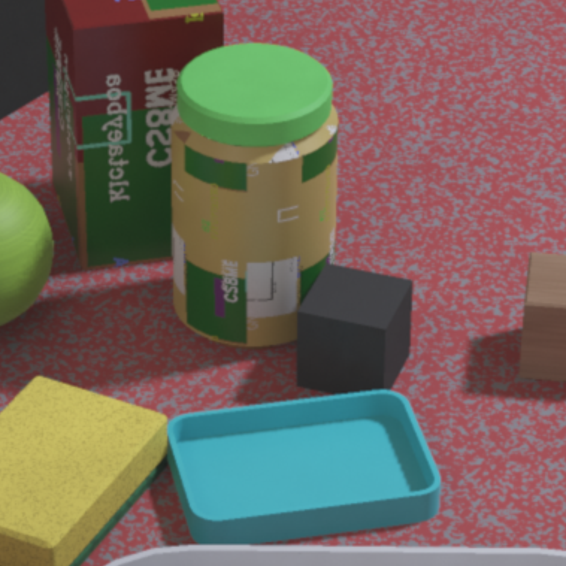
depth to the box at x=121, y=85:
1.35 meters
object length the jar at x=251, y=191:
0.14 meters
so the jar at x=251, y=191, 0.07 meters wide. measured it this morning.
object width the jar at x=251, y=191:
0.07 meters
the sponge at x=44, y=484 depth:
1.19 meters
